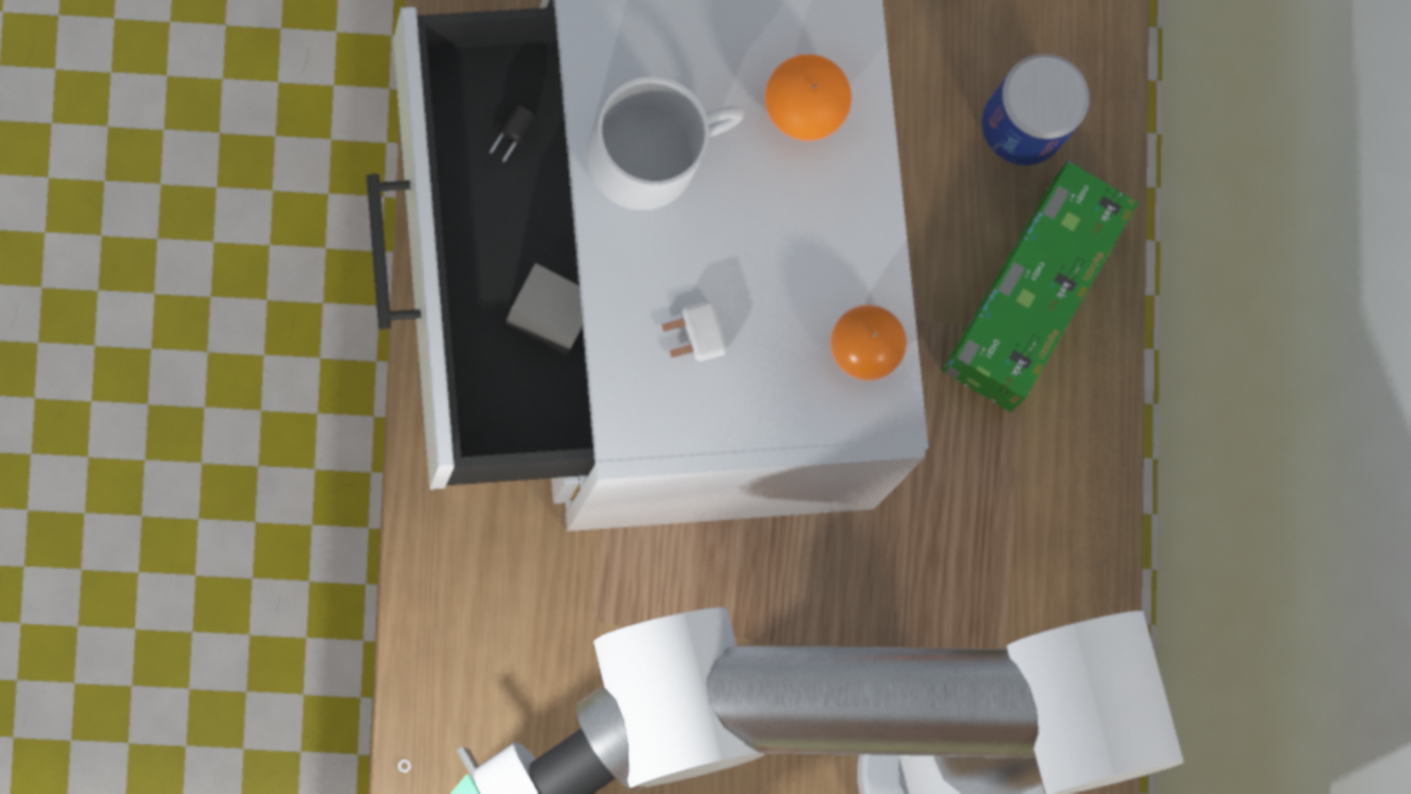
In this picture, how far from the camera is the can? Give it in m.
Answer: Around 4.1m
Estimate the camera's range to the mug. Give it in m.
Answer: Around 3.9m
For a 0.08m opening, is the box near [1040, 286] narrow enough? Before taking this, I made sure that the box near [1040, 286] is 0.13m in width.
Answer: No
